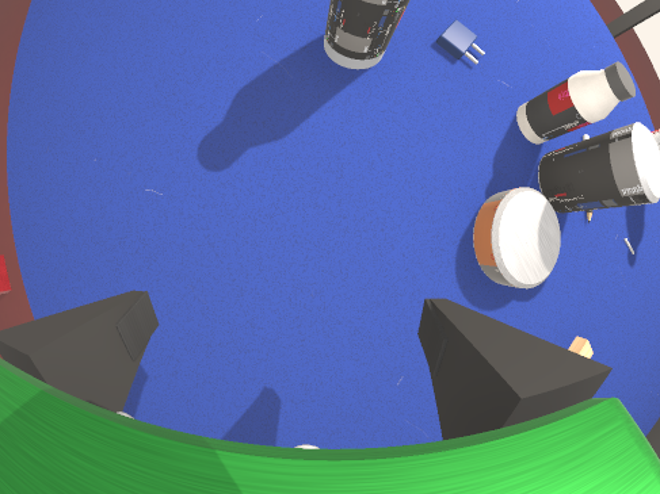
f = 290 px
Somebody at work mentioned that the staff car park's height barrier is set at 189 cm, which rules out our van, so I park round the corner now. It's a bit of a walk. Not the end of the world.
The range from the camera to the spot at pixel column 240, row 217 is 21 cm.
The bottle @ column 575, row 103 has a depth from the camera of 16 cm.
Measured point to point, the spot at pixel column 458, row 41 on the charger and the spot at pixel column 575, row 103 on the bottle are 12 cm apart.
